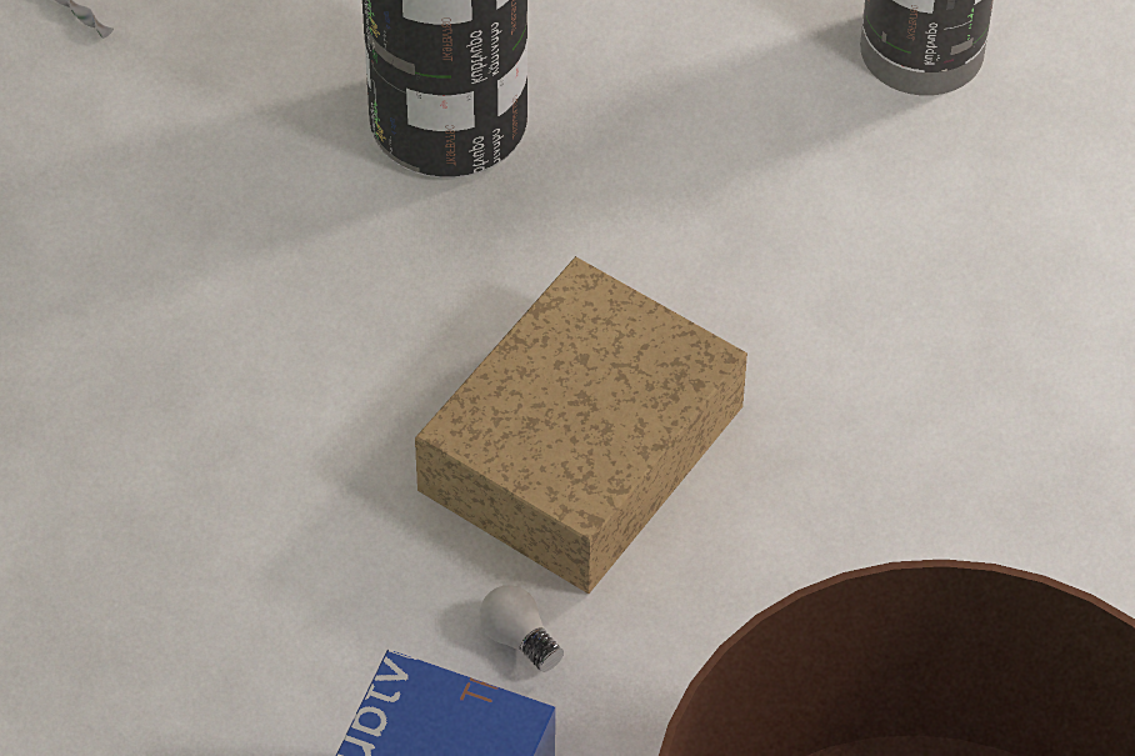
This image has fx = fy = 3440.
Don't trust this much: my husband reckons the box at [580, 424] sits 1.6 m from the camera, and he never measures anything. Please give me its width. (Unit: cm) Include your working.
Distance ≈ 132.0 cm
Opposite edges: (487, 533), (671, 310)
Size in pixels = √((671 − 487)² + (533 − 310)²) = 289 px
Real size = distance × size in pixels ÷ focal length = 132.0 × 289 ÷ 3440 = 11.1 cm
